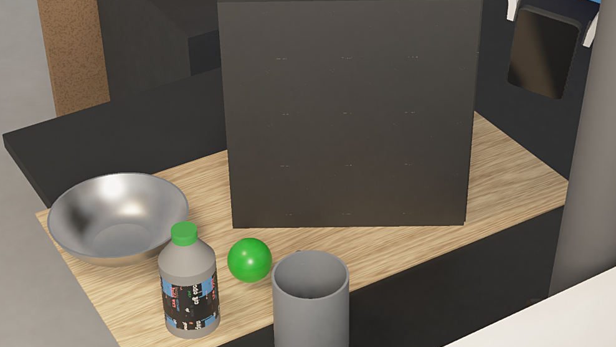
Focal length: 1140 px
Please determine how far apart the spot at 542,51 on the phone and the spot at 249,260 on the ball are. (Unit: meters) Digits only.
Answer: 0.43
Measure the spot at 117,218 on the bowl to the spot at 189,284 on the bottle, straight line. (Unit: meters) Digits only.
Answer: 0.27
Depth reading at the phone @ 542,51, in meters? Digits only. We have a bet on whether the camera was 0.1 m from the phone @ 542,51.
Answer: 1.35
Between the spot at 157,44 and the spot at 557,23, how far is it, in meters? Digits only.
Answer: 1.48
